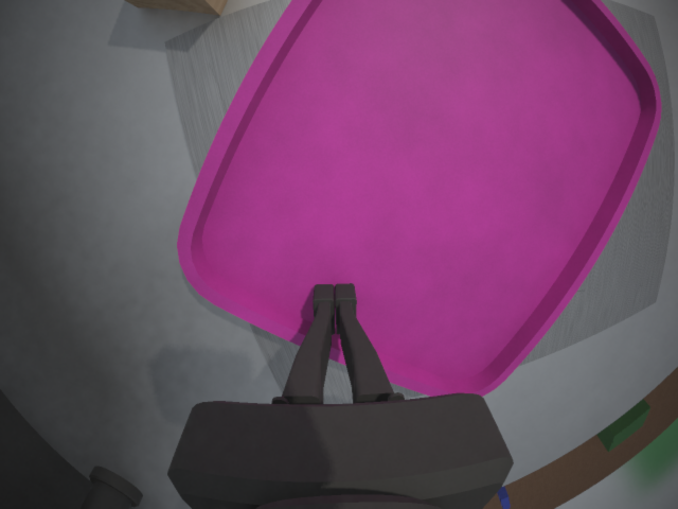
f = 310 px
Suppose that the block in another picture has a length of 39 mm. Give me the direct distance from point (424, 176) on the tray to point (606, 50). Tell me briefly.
~160 mm
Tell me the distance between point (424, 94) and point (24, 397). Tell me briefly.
I get 571 mm.
